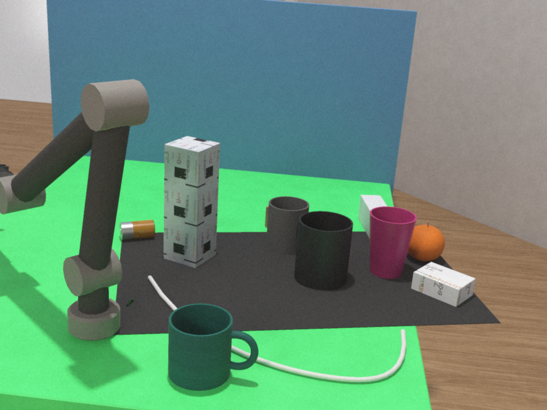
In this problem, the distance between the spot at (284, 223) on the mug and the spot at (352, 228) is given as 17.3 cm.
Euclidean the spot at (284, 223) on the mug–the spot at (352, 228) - 17.3 cm
